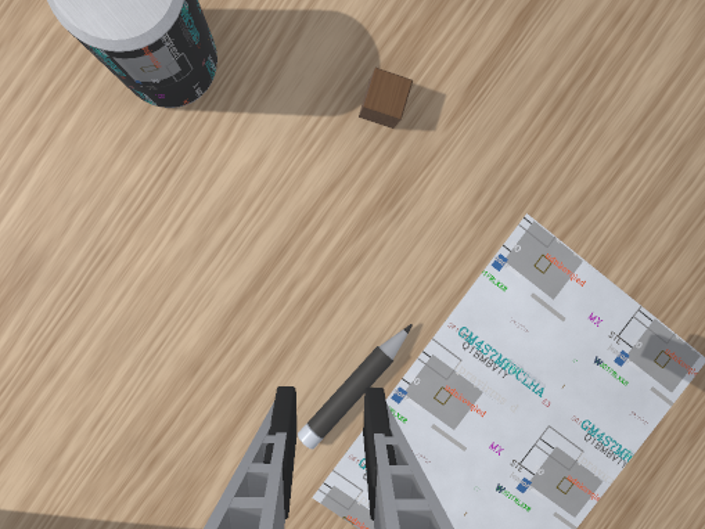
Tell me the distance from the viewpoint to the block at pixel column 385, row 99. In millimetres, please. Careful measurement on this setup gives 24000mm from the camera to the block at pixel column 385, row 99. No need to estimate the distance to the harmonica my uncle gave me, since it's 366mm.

Roughly 339mm. The 24000mm figure must have the wrong number or unit.

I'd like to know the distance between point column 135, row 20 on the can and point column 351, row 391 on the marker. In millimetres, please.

Around 281mm.

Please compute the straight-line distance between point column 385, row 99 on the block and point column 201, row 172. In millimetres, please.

Around 150mm.

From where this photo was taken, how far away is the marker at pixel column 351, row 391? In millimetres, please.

Around 357mm.

